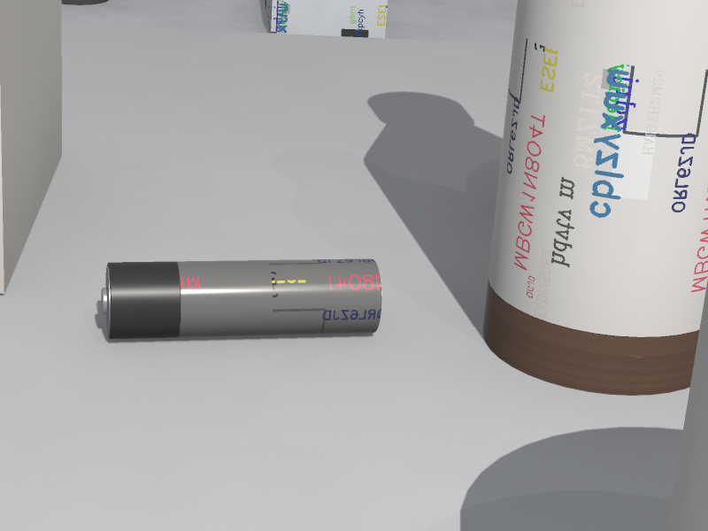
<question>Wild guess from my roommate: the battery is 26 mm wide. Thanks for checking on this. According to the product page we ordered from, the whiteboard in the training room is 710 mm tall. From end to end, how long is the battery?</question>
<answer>66 mm.</answer>
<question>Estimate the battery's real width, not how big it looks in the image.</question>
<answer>18 mm.</answer>
